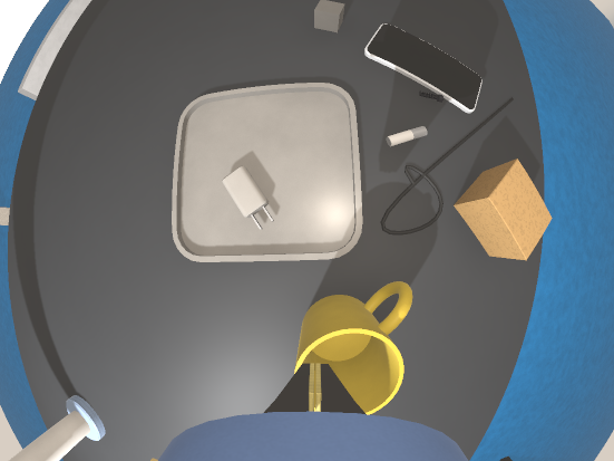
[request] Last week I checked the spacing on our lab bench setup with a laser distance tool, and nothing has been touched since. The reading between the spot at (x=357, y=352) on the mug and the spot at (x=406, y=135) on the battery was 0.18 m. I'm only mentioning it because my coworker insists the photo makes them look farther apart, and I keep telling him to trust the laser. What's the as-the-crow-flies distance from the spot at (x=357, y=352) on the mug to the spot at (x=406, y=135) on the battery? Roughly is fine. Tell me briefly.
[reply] Straight line: 0.18 m.
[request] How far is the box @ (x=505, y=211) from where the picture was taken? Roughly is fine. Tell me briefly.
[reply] 0.14 m from the camera.
